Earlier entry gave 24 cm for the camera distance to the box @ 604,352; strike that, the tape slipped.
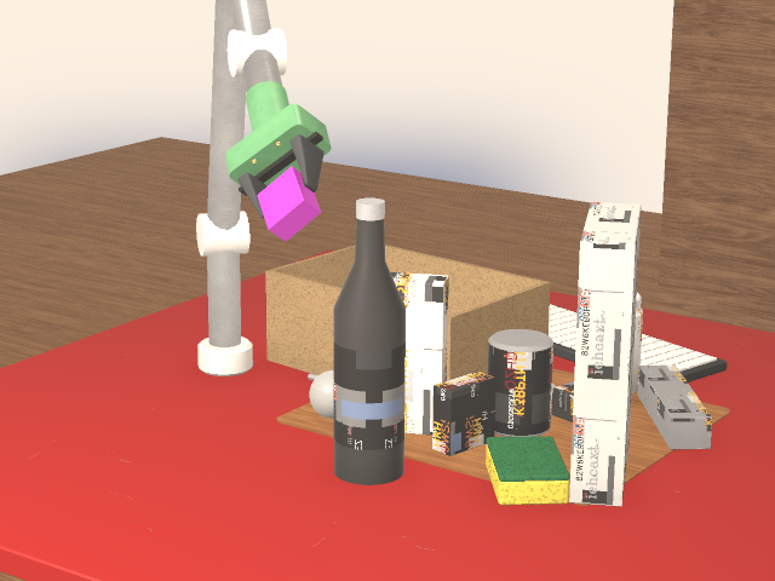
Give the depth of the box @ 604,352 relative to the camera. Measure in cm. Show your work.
Physical span ~ 32.0 cm
Edges: (596, 504), (611, 204)
Apparent span = sqrt((611 - 596)**2 + (504 - 204)**2) = 300 px
Focal length ~ 1690 px
Depth = focal length * physical span / apparent span = 1690 * 32.0 / 300 = 180.3 cm
